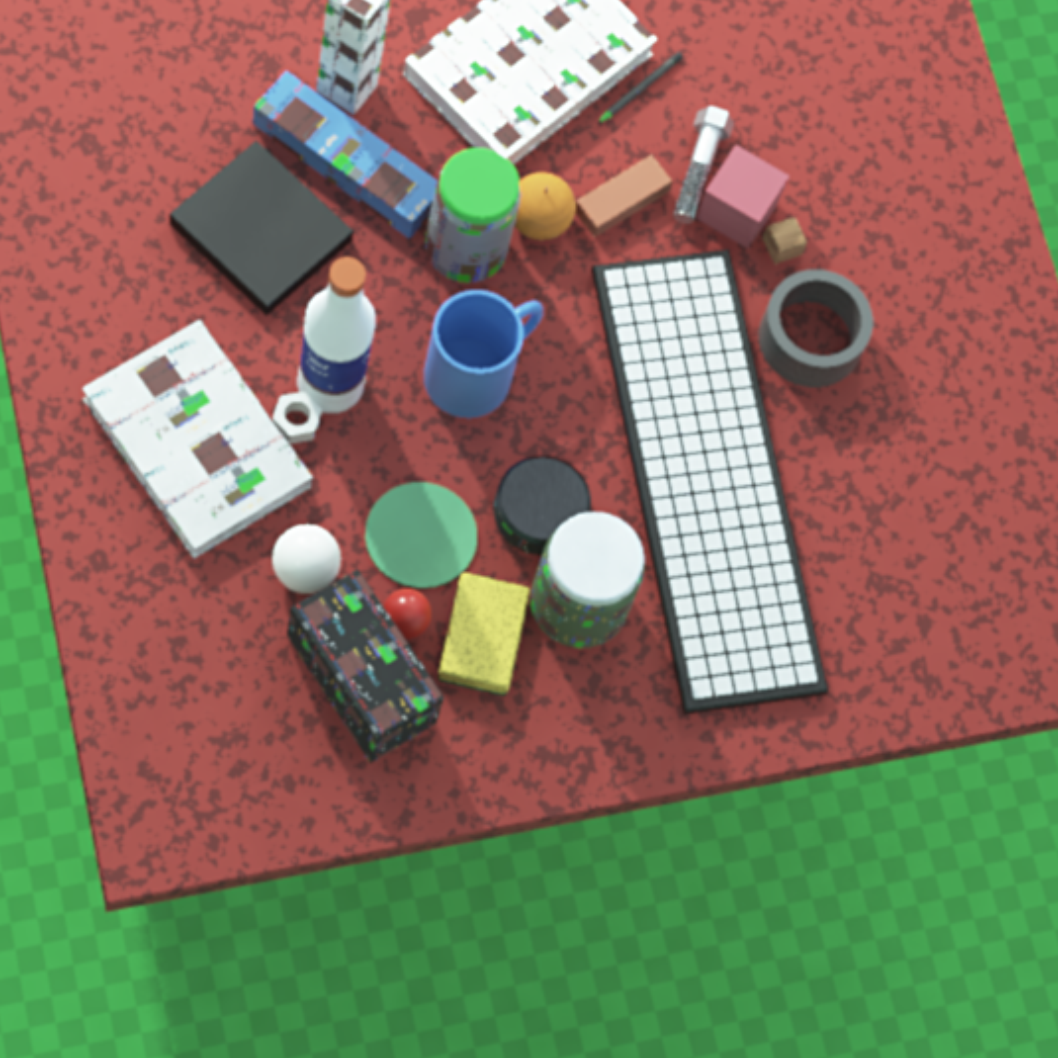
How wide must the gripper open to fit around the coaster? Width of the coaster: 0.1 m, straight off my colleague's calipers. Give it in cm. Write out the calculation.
Physical size = 10.0 cm (from the question)
There's nothing to calculate: the width is 10.0 cm.
